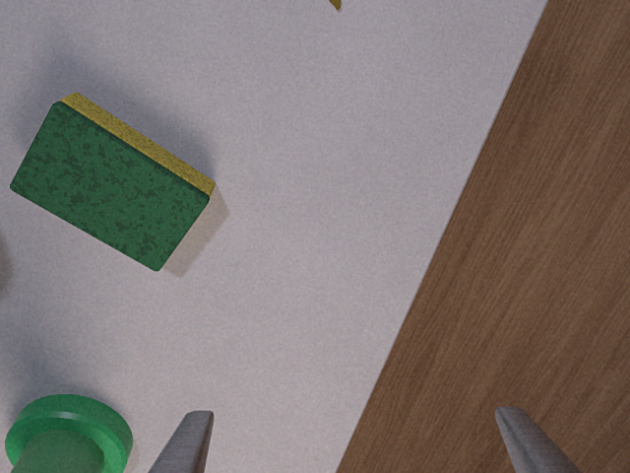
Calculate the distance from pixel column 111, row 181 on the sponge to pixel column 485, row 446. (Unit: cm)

A straight line from pixel column 111, row 181 on the sponge to pixel column 485, row 446 would be 166 cm long.

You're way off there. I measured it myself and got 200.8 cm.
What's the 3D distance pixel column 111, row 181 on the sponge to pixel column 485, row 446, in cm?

The distance from pixel column 111, row 181 on the sponge to pixel column 485, row 446 is 200.8 cm.

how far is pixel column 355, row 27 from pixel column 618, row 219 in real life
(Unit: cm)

Between pixel column 618, row 219 and pixel column 355, row 27, the distance is 149.6 cm.

